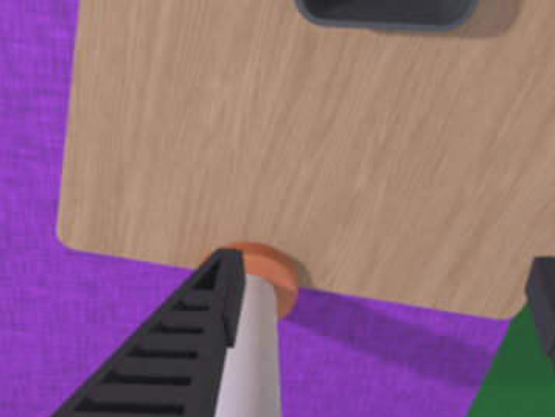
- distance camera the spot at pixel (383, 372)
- Somewhere near 649 mm.
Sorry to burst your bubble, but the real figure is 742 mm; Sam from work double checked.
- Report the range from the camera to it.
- The depth is 742 mm.
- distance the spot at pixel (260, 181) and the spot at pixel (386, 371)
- Straight line: 314 mm.
